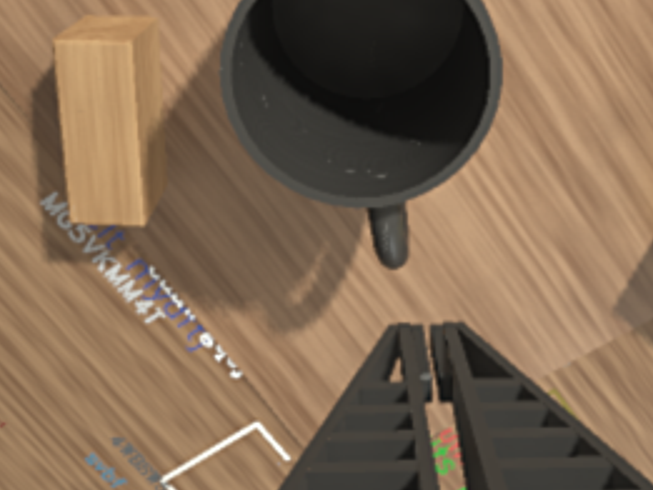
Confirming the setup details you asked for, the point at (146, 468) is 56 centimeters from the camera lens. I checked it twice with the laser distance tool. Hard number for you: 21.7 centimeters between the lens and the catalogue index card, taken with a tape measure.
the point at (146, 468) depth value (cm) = 56
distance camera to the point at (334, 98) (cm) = 43.3
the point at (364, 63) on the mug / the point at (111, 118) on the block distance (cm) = 12.1
